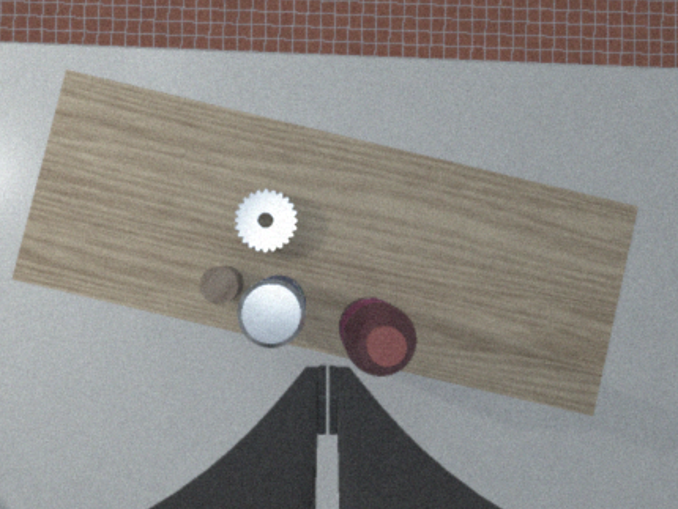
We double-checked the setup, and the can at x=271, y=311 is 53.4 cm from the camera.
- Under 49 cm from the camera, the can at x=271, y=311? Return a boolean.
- false
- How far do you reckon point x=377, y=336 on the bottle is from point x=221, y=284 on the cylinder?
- 18.1 cm
